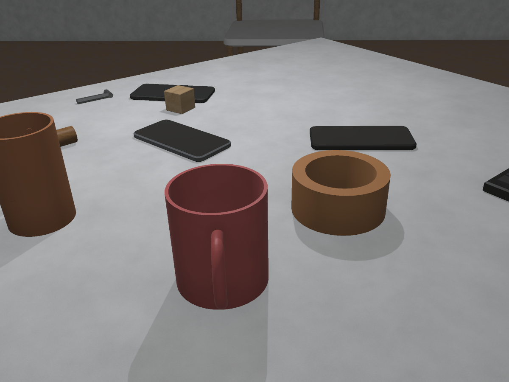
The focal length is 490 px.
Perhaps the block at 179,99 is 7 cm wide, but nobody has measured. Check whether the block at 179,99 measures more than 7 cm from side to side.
No.

